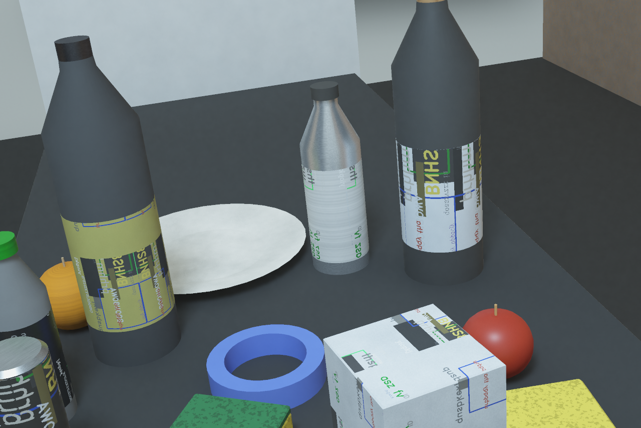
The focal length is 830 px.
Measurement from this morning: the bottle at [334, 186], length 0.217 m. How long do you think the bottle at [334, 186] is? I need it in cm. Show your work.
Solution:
Actual size = 21.7 cm (as stated)
So the length is 21.7 cm.
